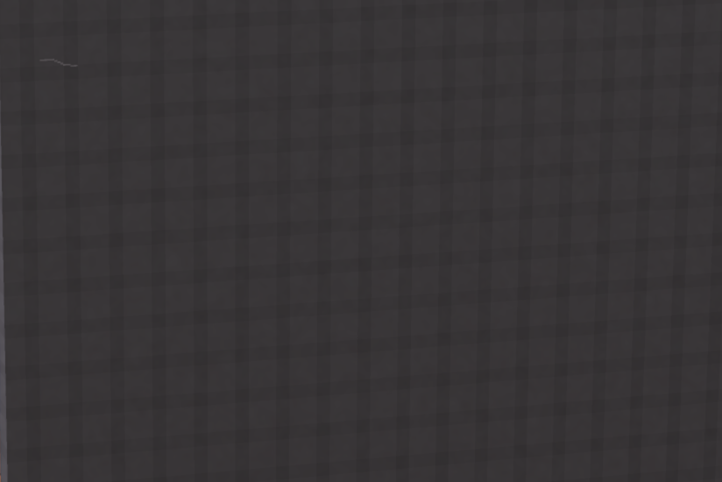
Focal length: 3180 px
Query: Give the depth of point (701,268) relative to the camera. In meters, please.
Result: 1.68 m
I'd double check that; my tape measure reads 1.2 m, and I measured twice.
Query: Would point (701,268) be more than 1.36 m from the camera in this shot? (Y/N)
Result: N
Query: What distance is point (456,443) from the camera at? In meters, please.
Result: 1.19 m
